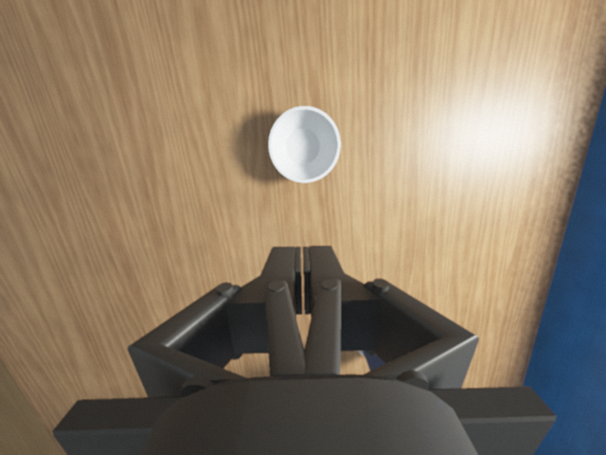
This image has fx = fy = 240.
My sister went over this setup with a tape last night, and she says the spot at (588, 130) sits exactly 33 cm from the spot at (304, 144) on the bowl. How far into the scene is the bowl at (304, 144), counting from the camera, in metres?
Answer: Around 0.248 m.
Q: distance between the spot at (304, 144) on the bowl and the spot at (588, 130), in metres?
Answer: 0.33 m.
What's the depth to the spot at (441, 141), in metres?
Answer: Around 0.263 m.
